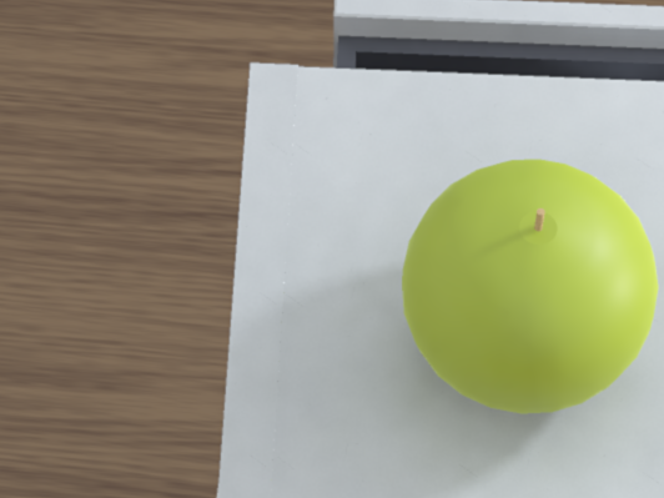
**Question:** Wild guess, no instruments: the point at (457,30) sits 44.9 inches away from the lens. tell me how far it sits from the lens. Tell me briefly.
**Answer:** About 41.1 inches from the camera.

